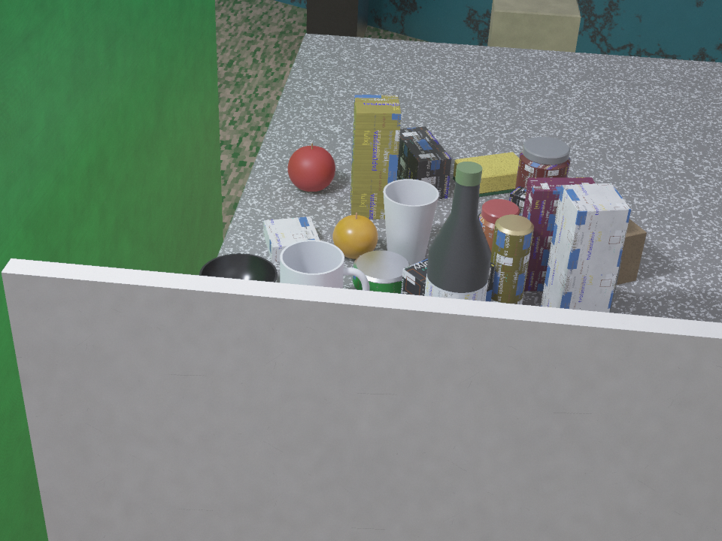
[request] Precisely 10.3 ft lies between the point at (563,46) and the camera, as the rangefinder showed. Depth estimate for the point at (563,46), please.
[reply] The point at (563,46) is at a depth of 10.3 ft.
